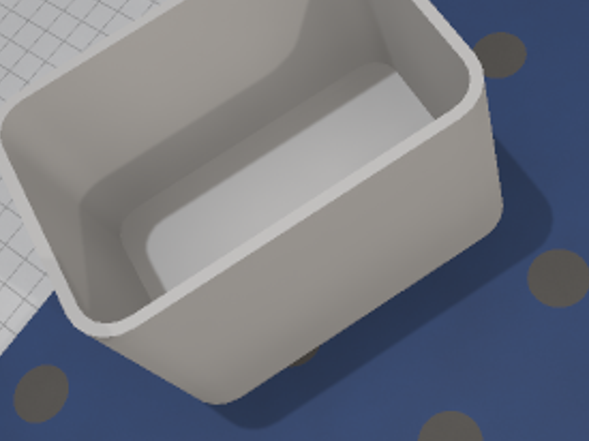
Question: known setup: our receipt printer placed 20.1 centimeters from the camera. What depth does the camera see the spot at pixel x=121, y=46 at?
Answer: 23.5 centimeters

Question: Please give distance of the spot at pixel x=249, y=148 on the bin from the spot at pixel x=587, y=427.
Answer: 13.8 centimeters

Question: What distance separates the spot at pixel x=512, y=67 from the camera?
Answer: 27.6 centimeters

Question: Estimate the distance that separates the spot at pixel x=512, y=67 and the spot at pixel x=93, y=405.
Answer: 16.9 centimeters

